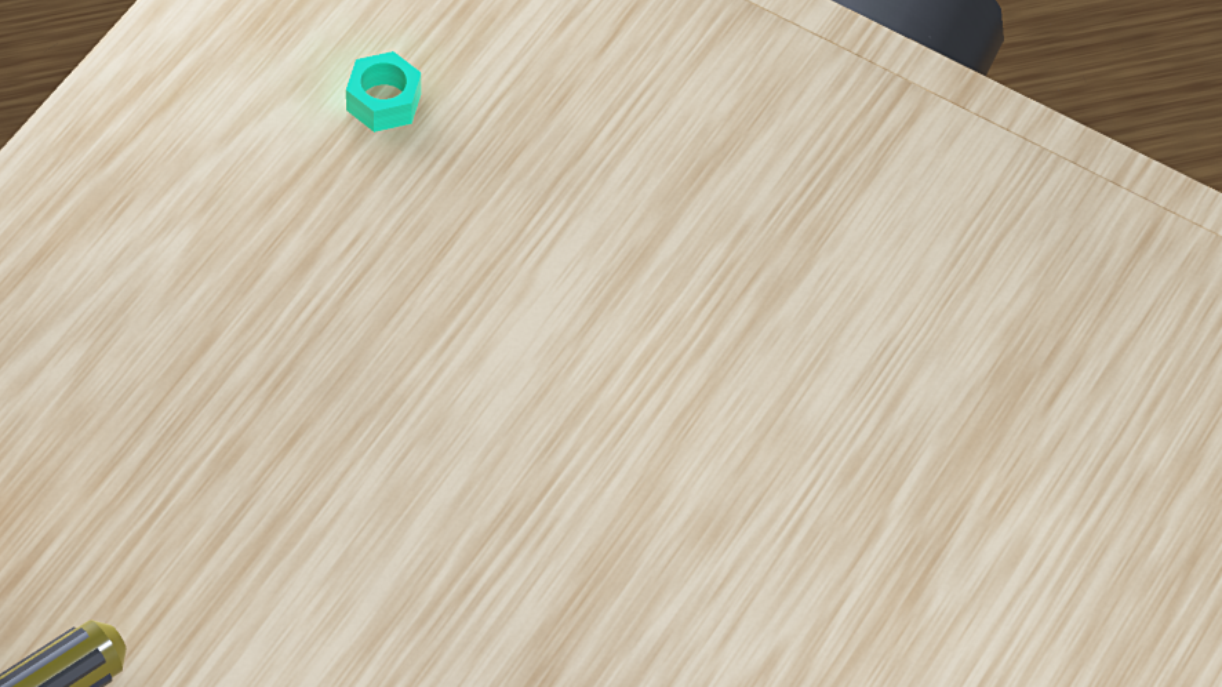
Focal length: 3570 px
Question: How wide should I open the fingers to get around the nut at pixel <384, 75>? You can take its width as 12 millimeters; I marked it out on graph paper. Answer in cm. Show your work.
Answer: True span ≈ 1.2 cm (from the question)
Answer: 1.2 cm
